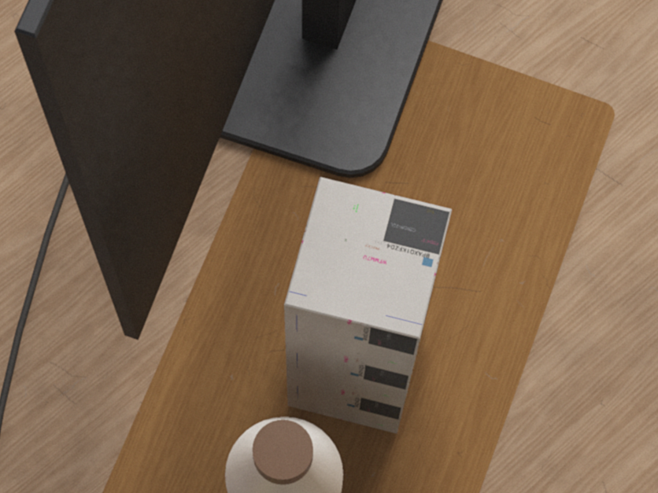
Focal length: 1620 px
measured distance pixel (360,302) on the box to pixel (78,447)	27cm
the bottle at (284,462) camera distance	79.4cm
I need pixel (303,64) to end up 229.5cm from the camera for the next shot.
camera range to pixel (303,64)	107.6cm
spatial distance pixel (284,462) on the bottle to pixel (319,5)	35.1cm
